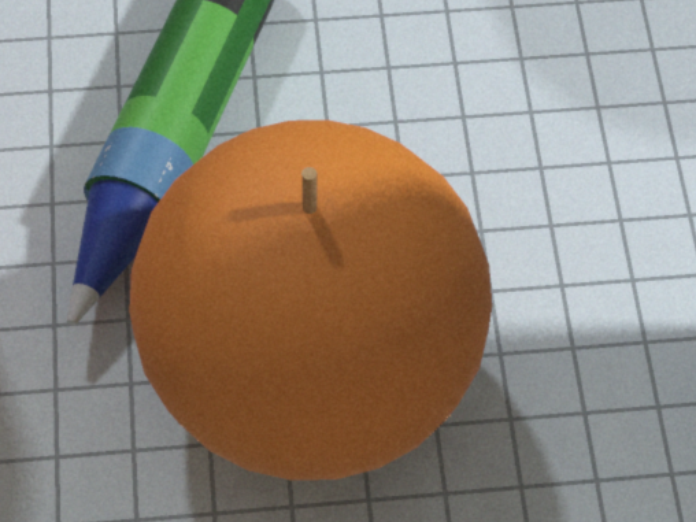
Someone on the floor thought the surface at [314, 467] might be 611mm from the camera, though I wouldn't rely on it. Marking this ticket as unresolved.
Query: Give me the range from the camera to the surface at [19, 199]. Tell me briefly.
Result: Roughly 401mm from the viewpoint.
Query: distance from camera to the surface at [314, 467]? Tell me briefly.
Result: It's 339mm away.
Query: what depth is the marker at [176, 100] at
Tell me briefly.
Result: 391mm from the camera.
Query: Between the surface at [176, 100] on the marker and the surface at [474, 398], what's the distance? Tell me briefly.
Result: It comes to 85mm.
